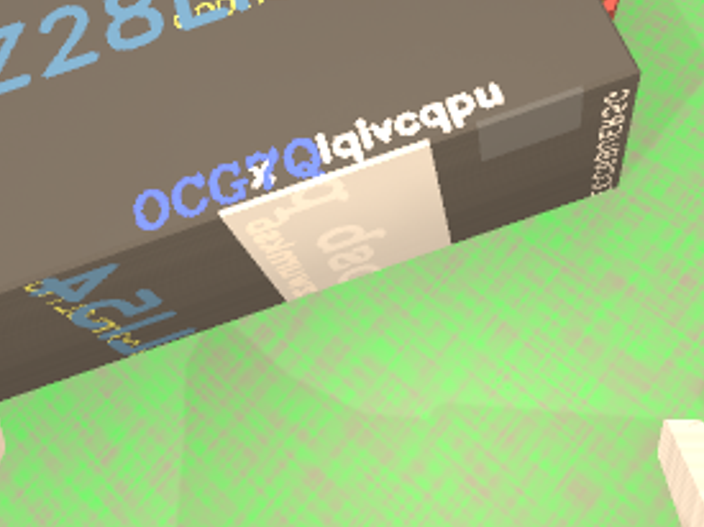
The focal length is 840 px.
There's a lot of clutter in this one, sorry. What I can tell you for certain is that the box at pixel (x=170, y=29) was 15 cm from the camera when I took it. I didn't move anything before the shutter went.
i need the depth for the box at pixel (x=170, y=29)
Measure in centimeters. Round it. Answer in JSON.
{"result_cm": 15}
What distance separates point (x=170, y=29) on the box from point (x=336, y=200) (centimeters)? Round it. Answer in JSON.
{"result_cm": 4}
